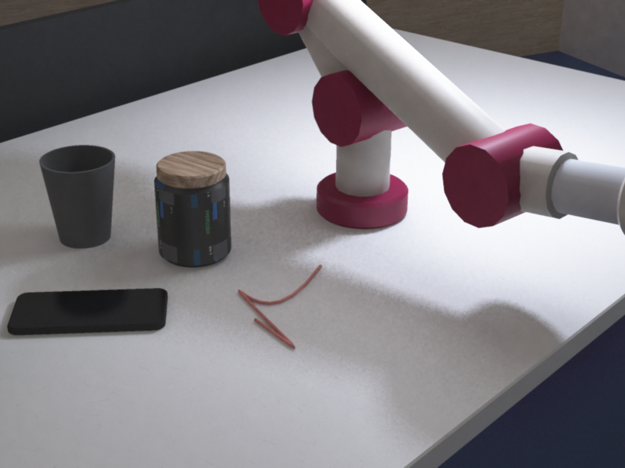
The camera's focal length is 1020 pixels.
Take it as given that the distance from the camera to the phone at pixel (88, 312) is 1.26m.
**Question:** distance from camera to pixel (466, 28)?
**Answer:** Approximately 5.698m

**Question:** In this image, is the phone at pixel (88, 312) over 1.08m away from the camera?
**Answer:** Yes

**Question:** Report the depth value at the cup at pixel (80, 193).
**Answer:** Approximately 1.385m

